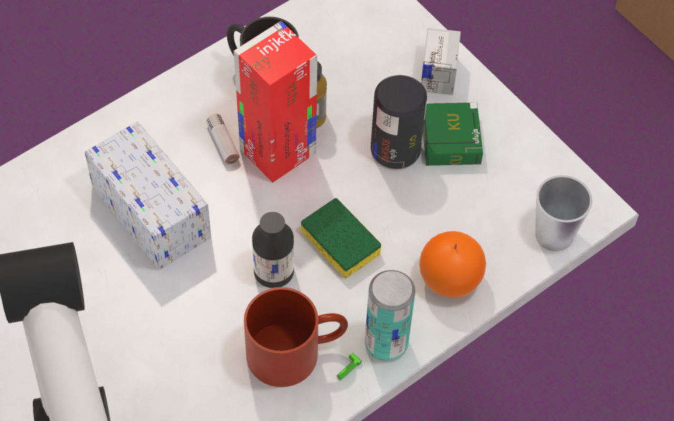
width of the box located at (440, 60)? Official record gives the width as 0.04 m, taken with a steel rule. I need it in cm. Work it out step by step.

Physical size ≈ 4.0 cm (as stated)
No estimate is needed, so the answer is 4.0 cm.
